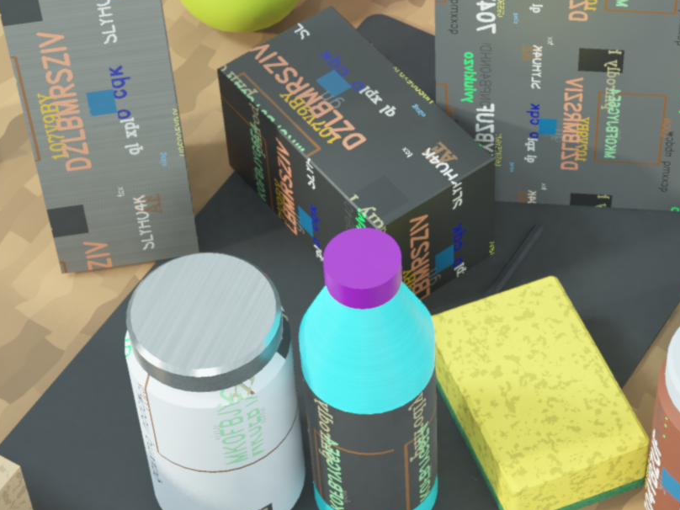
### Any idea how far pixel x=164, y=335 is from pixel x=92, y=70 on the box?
14.1 cm

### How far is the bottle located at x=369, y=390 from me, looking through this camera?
84.6 cm

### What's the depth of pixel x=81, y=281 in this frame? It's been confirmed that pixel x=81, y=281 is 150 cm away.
150 cm

